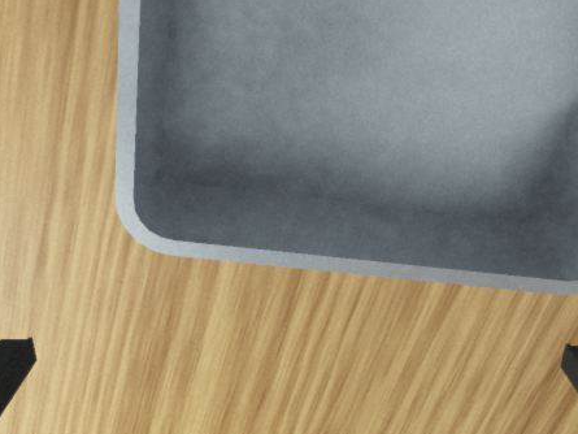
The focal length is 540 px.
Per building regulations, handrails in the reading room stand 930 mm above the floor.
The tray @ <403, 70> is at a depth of 153 mm.
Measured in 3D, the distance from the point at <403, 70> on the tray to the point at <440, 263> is 56 mm.
